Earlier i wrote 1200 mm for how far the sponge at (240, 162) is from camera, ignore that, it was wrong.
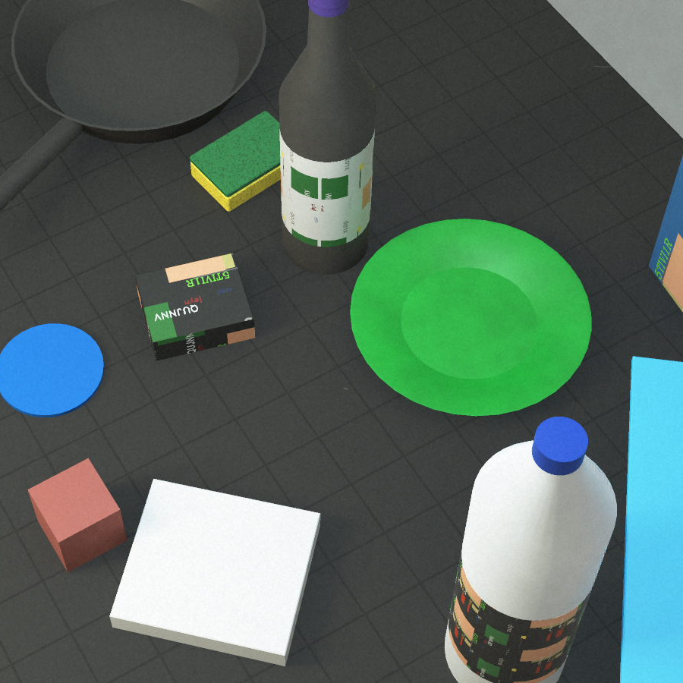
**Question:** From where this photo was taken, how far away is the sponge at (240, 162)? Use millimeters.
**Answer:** 1373 mm.

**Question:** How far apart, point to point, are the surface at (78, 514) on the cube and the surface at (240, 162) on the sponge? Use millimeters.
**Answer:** Around 383 mm.

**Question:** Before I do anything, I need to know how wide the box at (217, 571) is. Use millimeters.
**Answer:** Roughly 135 mm.

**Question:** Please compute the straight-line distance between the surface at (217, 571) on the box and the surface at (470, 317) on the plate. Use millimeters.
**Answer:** ~319 mm

